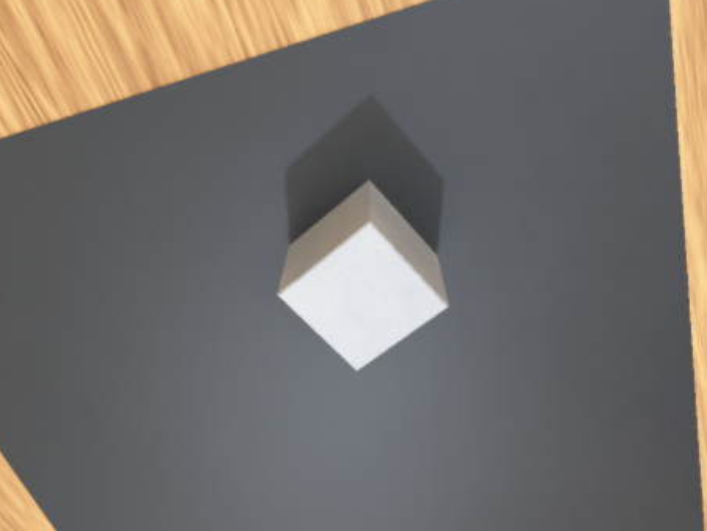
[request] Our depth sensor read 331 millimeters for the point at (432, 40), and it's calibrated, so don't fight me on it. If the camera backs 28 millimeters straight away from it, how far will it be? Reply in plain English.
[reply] That would be 359 millimeters.
